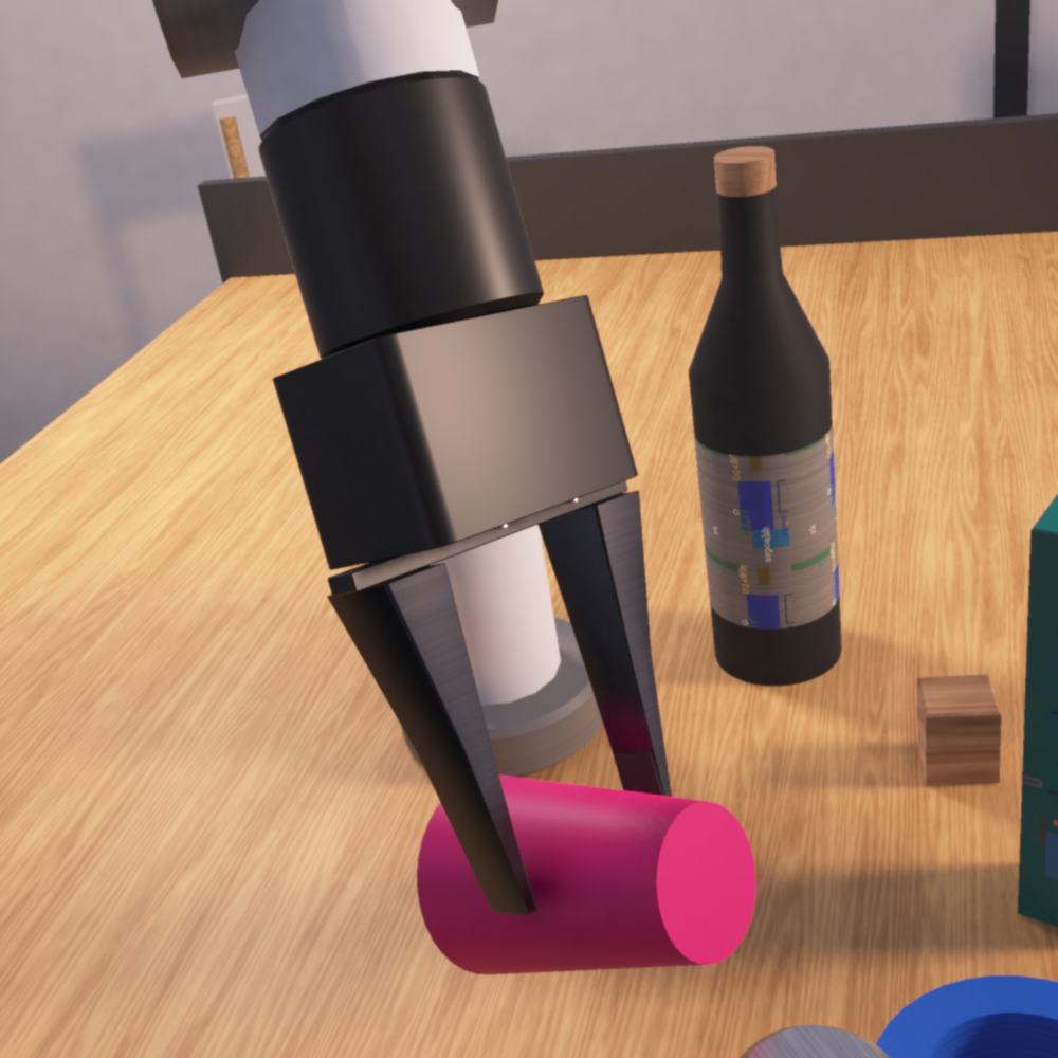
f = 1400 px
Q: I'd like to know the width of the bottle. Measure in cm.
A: 7.4
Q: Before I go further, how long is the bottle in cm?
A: 30.6
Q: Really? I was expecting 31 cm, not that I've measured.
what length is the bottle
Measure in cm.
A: 30.6
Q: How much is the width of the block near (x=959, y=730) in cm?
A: 4
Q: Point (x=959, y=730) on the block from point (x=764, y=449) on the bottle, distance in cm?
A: 17.4
